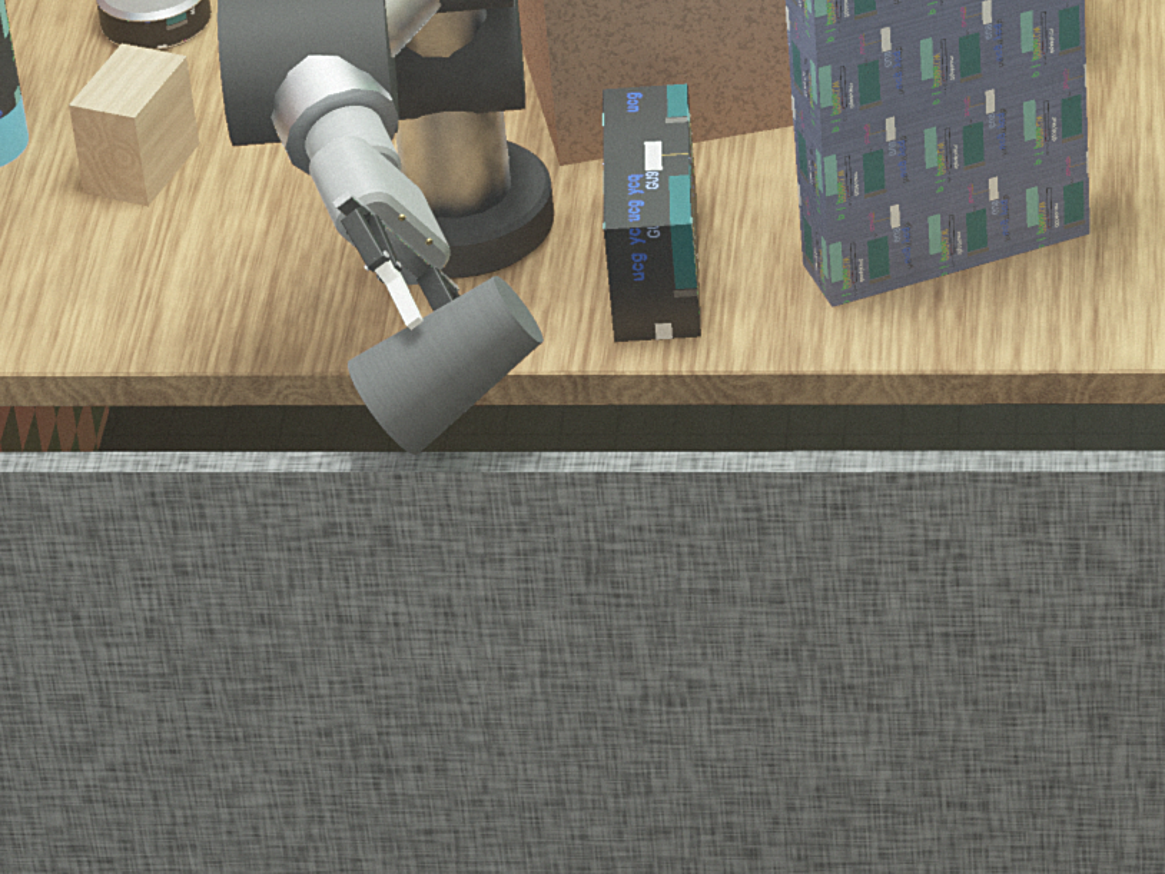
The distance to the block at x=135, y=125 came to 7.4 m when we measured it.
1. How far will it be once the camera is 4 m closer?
That would be 3.4 m.
